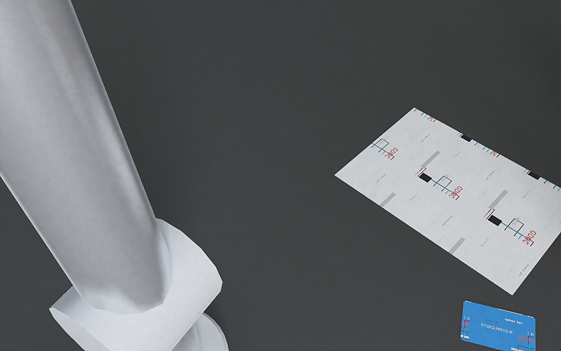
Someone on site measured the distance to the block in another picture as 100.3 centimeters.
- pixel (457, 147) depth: 85.8 centimeters
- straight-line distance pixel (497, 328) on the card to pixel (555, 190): 25.9 centimeters
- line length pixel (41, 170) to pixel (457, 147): 68.8 centimeters
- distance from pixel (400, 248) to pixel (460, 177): 16.8 centimeters
